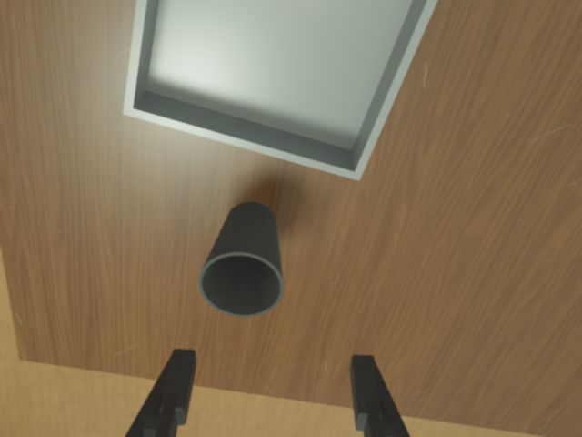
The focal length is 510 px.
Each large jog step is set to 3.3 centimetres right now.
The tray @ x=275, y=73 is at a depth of 44.1 centimetres.
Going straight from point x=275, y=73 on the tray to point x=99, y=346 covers 41.9 centimetres.
